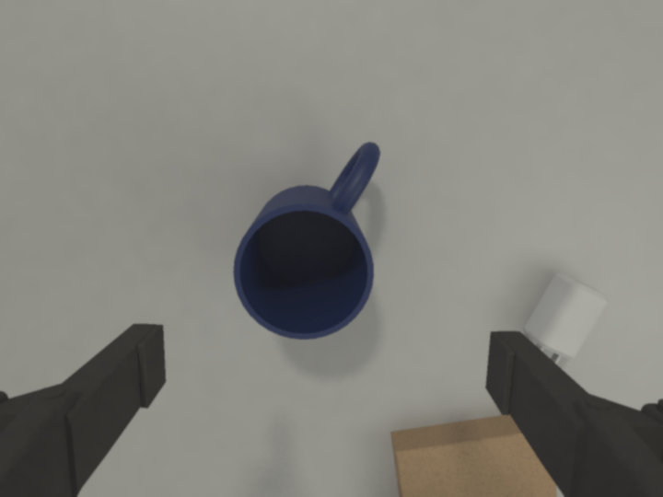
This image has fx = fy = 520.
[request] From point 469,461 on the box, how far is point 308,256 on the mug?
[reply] 0.169 metres
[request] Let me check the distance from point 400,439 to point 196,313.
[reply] 0.159 metres
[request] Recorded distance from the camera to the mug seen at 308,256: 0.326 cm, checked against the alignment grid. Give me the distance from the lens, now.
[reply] I think there's been a mix-up: it looks like 0.326 metres, not 0.326 cm.
